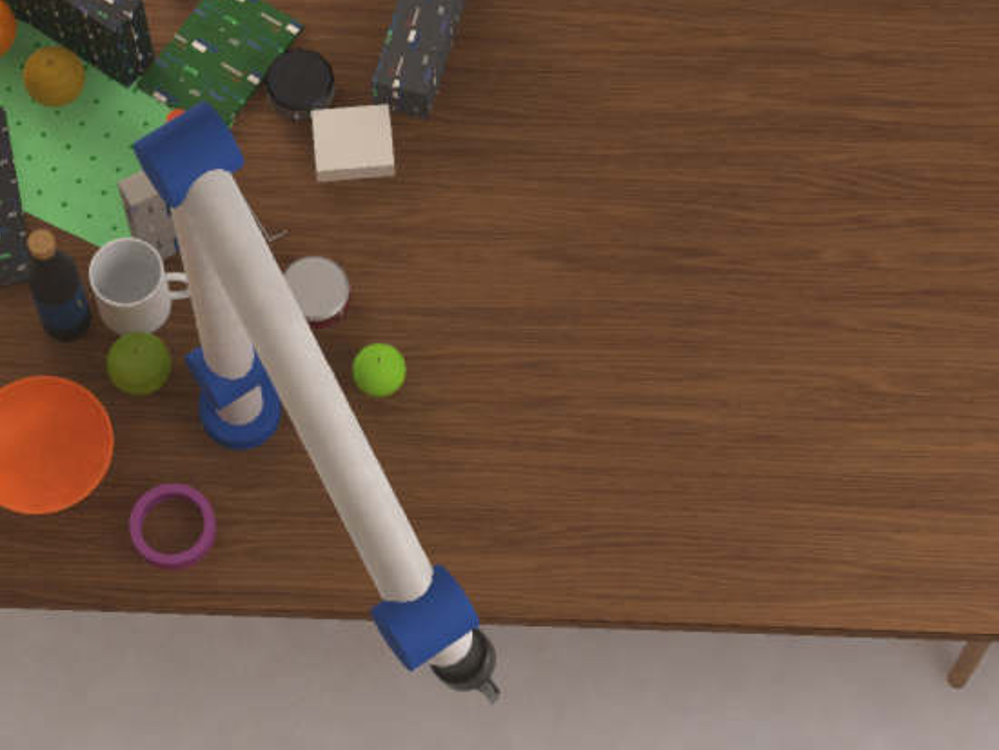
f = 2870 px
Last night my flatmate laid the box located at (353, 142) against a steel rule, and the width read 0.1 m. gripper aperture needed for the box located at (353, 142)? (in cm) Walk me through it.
Actual size ≈ 10.0 cm (given)
Answer: 10.0 cm
